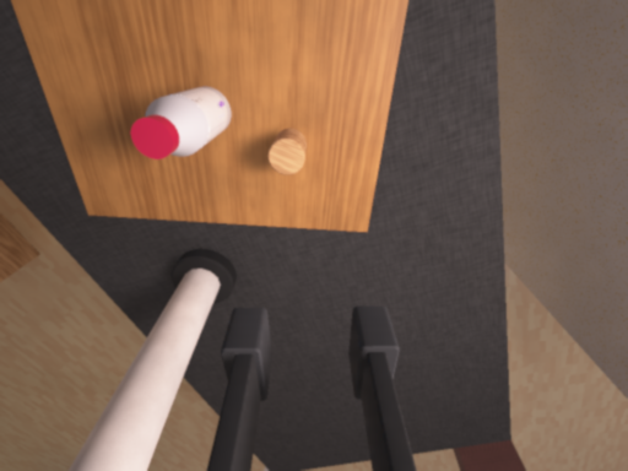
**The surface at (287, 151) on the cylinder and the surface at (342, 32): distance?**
0.128 meters

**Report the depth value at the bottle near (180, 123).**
0.236 meters

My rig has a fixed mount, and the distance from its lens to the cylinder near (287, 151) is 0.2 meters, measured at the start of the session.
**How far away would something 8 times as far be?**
1.6 meters

